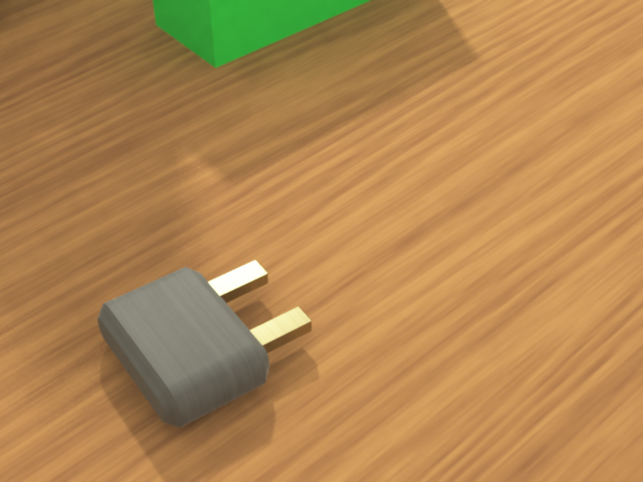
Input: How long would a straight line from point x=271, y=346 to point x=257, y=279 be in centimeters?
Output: 2.4 cm
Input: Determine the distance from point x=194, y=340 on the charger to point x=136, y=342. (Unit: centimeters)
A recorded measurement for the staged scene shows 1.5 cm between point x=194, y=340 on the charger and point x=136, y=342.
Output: 1.5 cm
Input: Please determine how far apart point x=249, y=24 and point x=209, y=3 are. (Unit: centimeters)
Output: 2.3 cm
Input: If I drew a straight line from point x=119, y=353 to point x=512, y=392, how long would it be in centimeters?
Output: 10.4 cm
